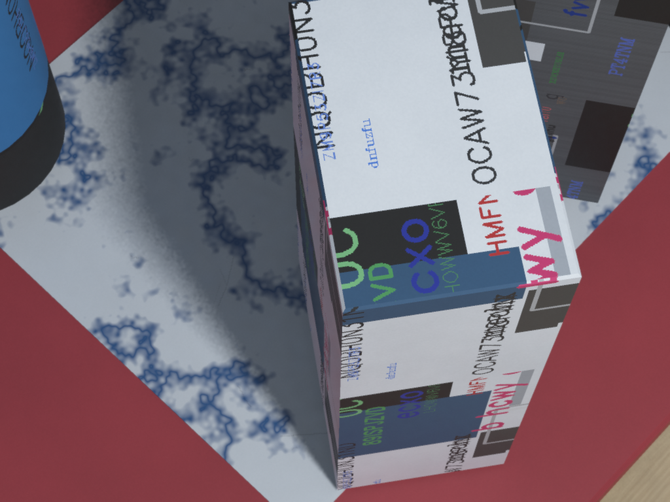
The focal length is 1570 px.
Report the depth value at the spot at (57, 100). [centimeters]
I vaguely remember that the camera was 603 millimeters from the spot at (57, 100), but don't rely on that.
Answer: 60.5 centimetres
